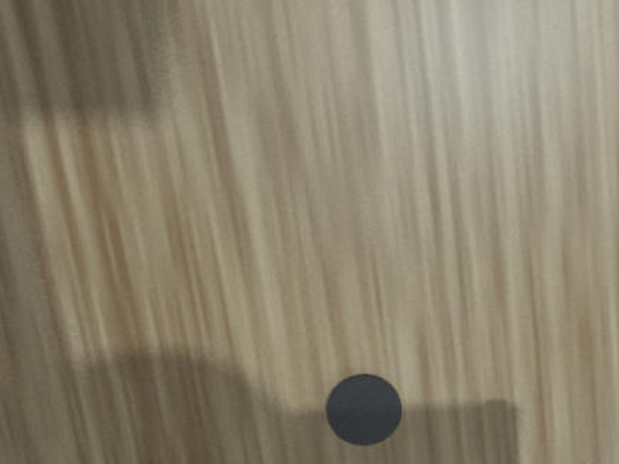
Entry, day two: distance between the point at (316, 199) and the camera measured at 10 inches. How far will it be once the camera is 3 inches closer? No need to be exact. Going by the figure you gave, it's 7 inches.
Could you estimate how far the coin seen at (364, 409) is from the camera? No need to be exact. 11 inches.
